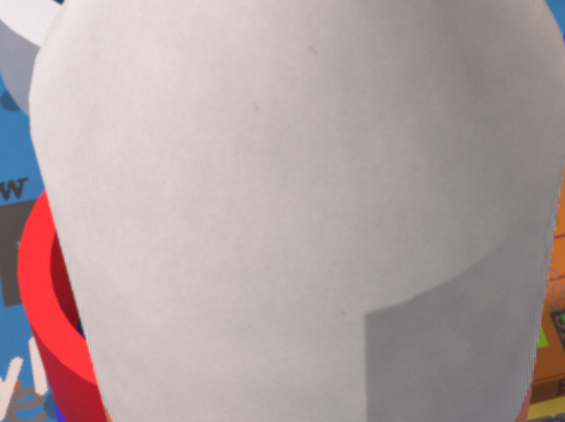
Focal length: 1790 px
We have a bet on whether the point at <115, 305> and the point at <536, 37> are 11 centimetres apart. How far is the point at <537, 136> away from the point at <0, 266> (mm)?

Approx. 305 mm

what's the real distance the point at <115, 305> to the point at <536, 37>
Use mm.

Approx. 79 mm

